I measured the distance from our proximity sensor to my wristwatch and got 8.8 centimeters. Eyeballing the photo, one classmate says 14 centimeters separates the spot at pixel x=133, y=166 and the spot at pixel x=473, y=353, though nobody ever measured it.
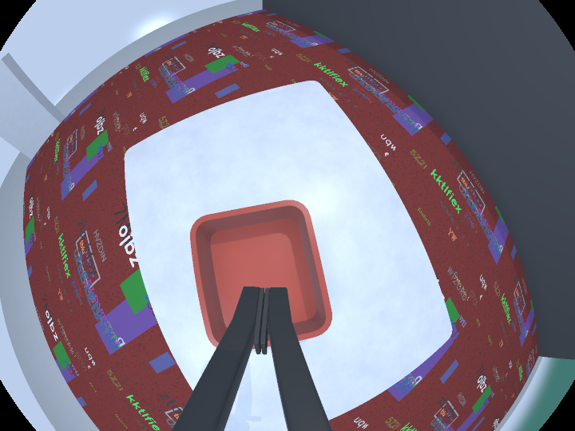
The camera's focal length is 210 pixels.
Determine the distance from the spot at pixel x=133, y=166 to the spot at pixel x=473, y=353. approximately 77 centimeters
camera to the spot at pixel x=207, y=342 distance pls approximately 23.4 centimeters
